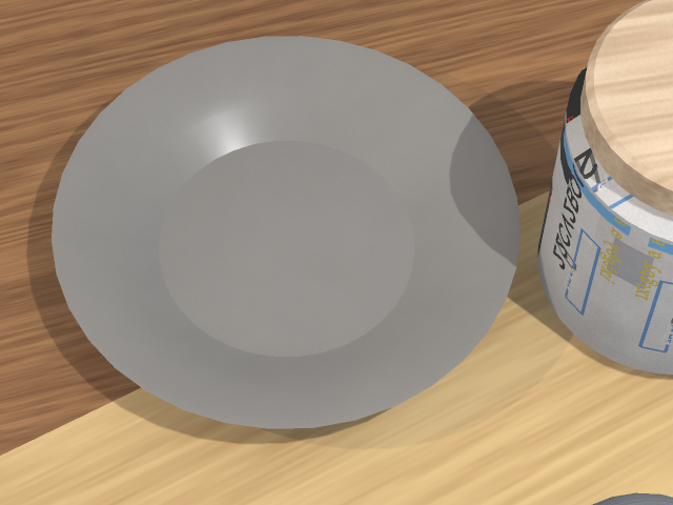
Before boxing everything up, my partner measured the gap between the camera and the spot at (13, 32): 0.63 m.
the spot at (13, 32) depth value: 0.63 m.
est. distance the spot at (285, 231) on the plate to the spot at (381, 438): 0.078 m.
